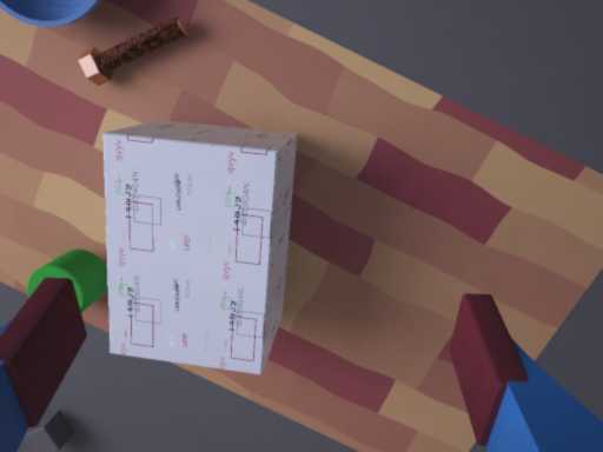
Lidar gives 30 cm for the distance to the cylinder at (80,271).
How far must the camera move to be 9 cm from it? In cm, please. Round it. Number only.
21

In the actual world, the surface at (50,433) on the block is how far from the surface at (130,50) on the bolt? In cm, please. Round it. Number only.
26

